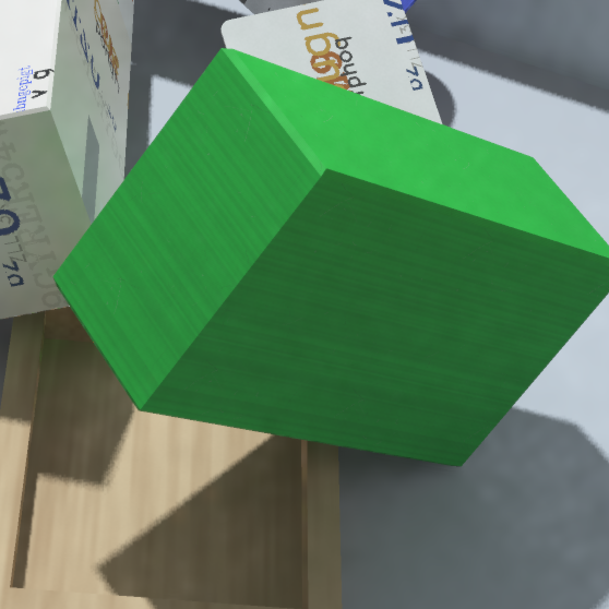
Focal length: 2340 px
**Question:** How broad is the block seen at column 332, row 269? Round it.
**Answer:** About 3 in.

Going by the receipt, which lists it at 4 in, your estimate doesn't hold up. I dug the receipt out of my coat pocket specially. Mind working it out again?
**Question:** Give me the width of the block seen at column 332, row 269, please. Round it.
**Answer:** 4 in.

